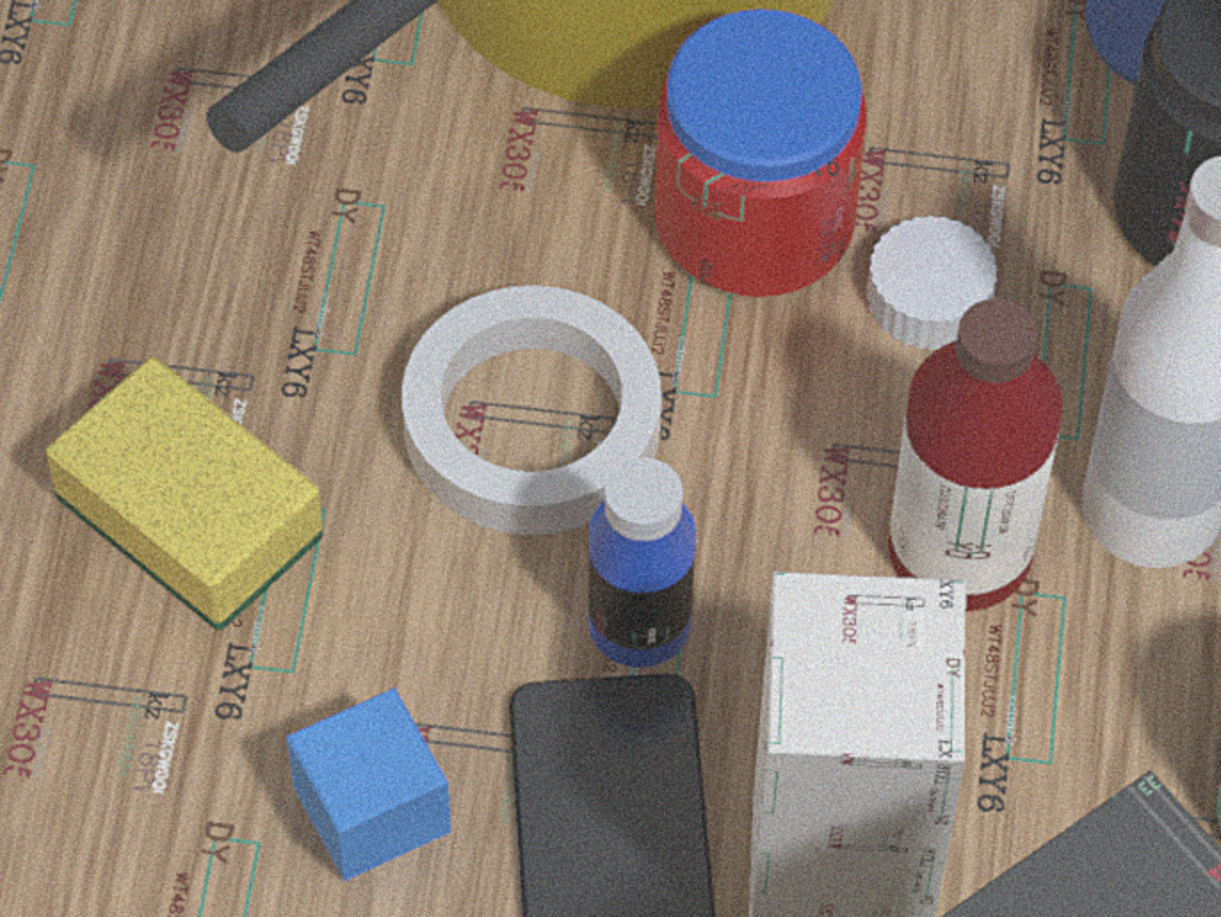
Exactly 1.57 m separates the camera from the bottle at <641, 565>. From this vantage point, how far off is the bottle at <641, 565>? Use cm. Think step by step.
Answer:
Distance from the camera ≈ 157.0 cm, as given
So the depth is 157.0 cm.
